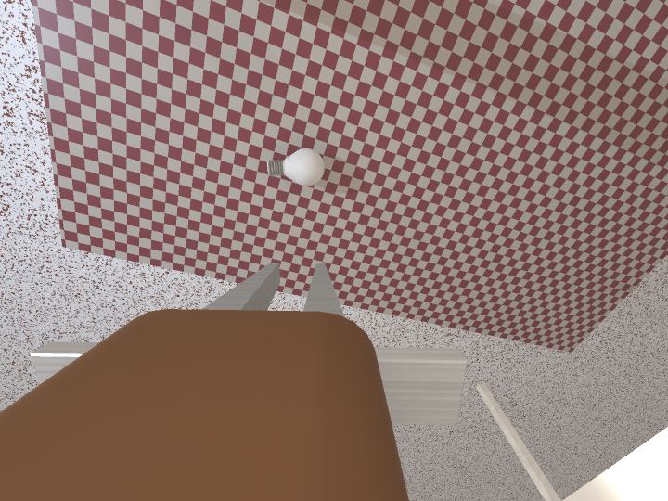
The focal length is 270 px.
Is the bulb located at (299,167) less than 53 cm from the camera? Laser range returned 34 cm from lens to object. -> Yes
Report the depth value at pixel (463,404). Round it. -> 199 cm
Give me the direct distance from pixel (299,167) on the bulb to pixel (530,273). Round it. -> 48 cm
